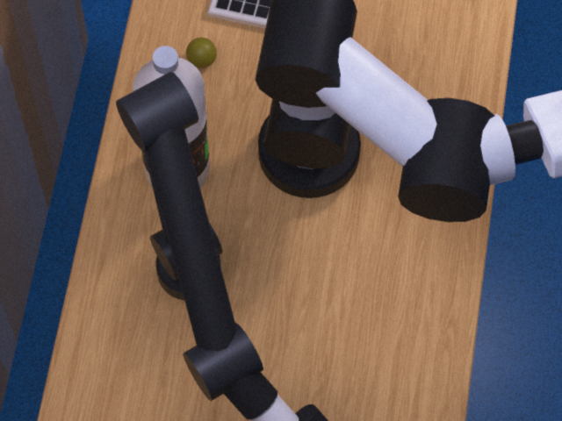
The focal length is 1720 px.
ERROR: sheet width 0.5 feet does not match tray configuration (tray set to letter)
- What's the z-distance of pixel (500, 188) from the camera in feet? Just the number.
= 10.6
